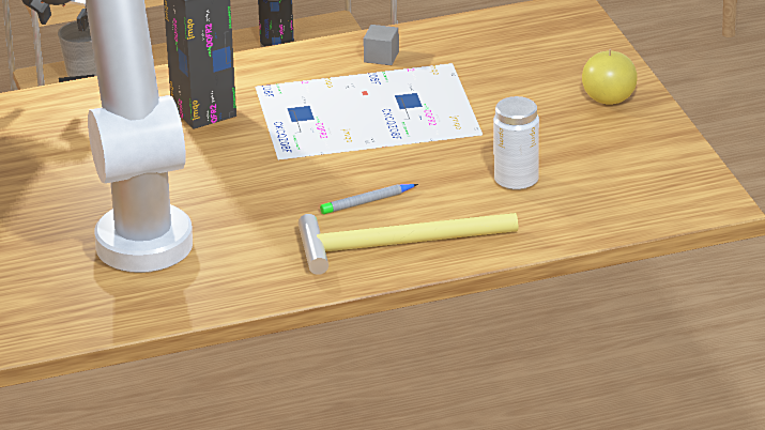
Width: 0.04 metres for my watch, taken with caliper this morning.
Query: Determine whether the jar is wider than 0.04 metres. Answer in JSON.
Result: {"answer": true}
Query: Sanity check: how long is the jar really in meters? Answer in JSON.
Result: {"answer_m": 0.13}
